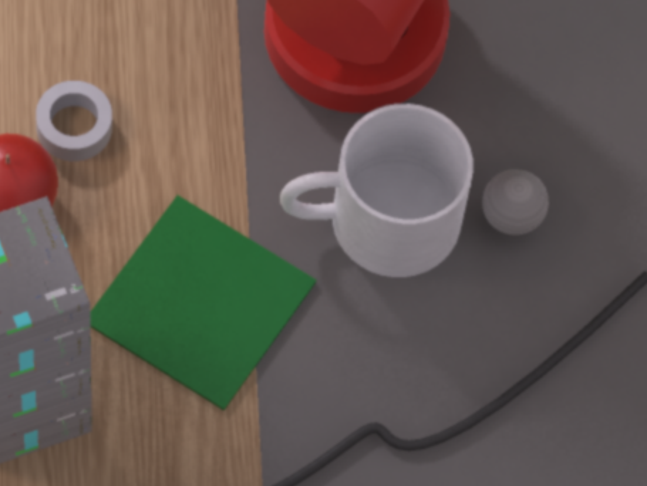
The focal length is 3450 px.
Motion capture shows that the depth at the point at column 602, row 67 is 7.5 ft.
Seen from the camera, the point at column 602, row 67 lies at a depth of 7.5 ft.
